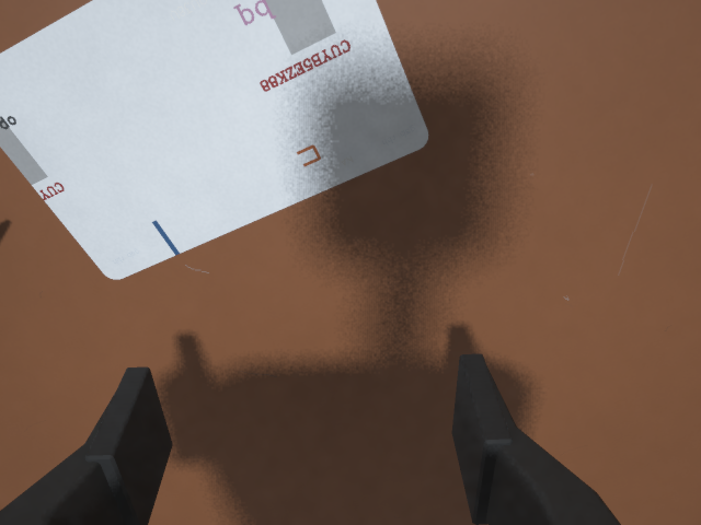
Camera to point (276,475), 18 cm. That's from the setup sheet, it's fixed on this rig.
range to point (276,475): 18 cm
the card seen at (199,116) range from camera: 12 cm
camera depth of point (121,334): 15 cm
